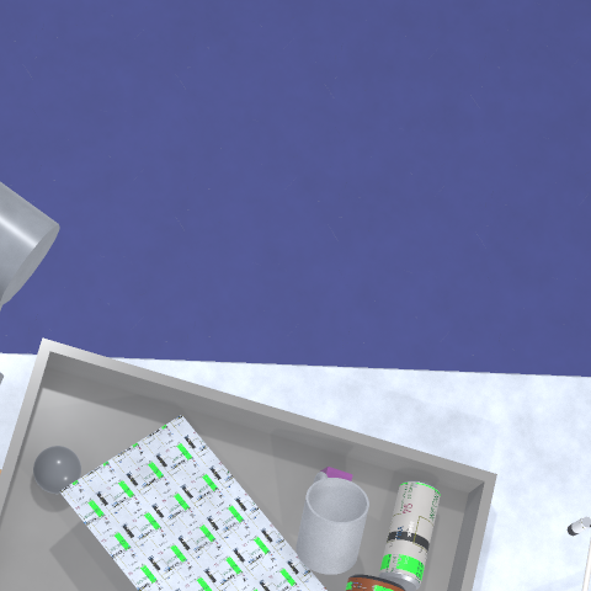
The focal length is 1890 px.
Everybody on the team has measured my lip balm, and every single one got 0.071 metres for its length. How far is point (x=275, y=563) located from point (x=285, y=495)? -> 0.12 metres
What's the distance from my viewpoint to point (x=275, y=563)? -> 2.32 metres
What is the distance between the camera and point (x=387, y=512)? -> 2.43 metres
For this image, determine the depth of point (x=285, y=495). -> 2.41 metres
